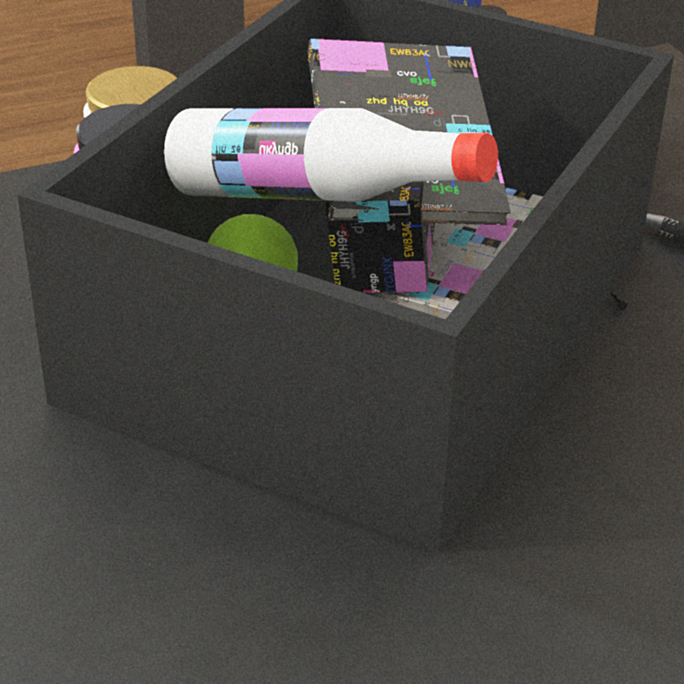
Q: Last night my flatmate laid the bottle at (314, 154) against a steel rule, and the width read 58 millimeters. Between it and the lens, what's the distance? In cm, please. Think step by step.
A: Physical span = 5.8 cm (given)
Endpoints: (331, 108), (331, 200)
Span in the image = 200 - 108 = 92 px
Focal length: about 1450 px
Depth = focal length * physical span / span in the image = 1450 * 5.8 / 92 = 91.4 cm
